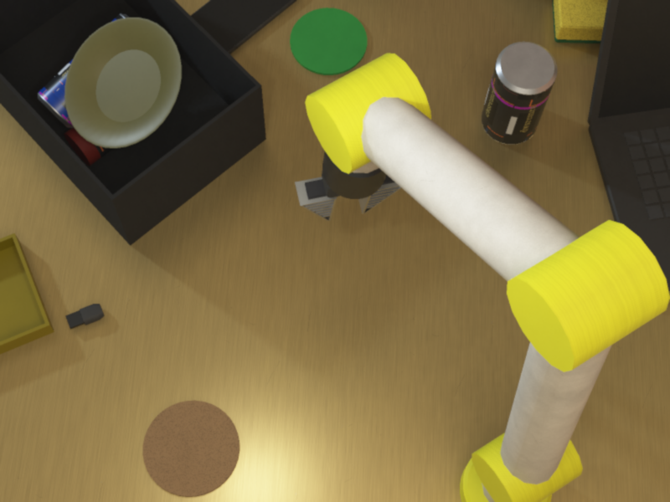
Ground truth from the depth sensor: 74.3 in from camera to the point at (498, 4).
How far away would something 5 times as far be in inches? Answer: 371.5 in
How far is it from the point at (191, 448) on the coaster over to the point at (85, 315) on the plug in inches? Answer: 10 in
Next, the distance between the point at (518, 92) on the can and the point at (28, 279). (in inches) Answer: 30.4 in
